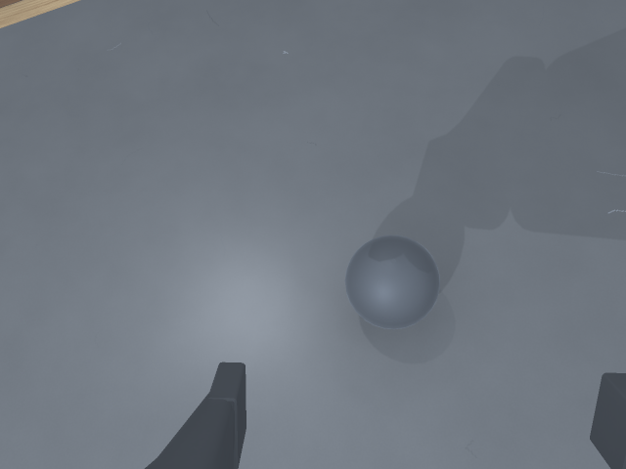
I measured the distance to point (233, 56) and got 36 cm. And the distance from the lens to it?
36 cm
